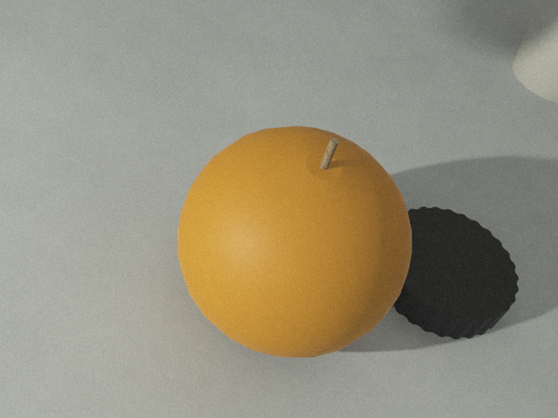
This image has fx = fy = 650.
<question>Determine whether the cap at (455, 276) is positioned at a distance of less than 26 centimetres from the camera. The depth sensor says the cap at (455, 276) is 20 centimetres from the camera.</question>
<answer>yes</answer>
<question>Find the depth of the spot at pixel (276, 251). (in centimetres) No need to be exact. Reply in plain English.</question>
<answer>The camera is 14 centimetres from the spot at pixel (276, 251).</answer>
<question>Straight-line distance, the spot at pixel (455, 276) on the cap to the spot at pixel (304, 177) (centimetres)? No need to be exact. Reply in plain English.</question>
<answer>Straight line: 8 centimetres.</answer>
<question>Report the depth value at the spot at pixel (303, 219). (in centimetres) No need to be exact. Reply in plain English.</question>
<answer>It's 14 centimetres away.</answer>
